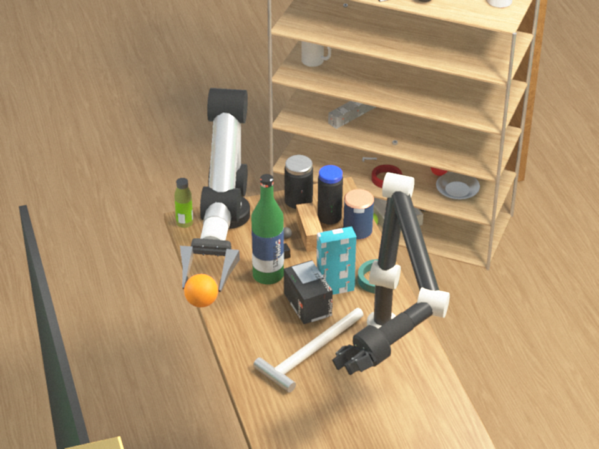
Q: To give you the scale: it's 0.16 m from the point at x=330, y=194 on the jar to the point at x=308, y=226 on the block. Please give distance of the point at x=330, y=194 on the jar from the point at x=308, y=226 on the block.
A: 0.16 m
